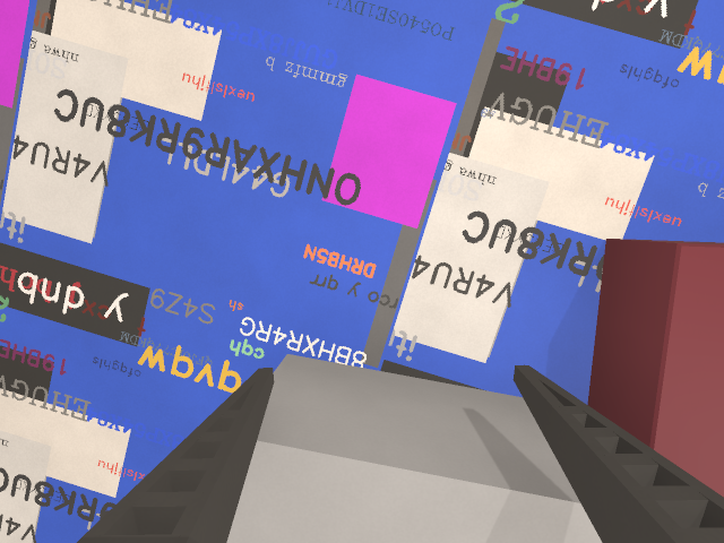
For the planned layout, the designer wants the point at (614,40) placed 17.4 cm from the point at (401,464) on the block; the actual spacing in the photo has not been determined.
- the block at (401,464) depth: 10.1 cm
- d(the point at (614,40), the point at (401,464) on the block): 16.3 cm
